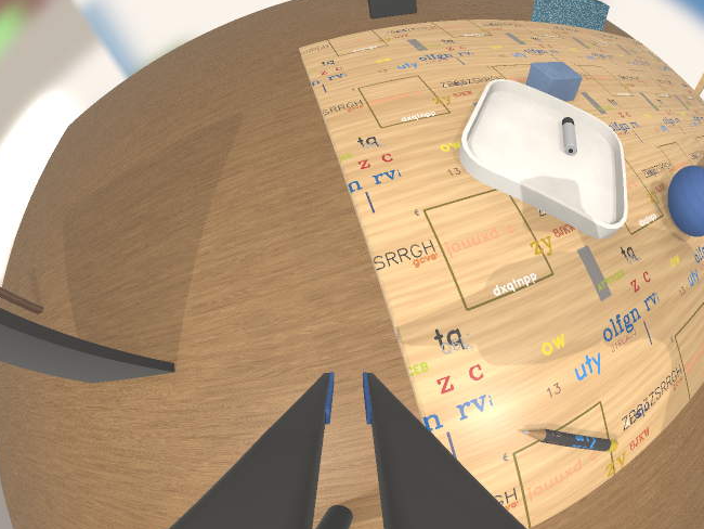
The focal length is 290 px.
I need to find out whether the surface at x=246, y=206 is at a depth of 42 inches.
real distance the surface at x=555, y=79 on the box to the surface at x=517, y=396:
12.6 inches.
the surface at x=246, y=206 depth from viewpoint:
48.4 inches.
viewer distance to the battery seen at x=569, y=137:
8.3 inches.
